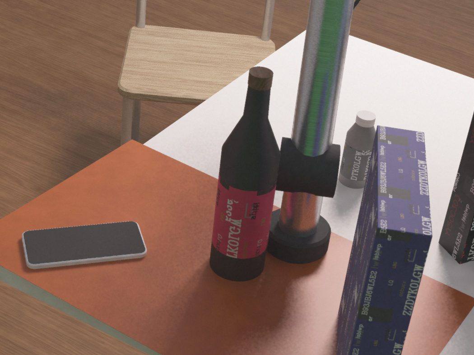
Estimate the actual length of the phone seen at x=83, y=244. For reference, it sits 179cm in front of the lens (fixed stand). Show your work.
Depth ≈ 179.0 cm (from the question)
Endpoints: (24, 250), (142, 238)
Apparent size = √((142 − 24)² + (250 − 238)²) = 119 px
Focal length ≈ 970 px
Actual size = depth × apparent size ÷ focal length = 179.0 × 119 ÷ 970 = 22.0 cm
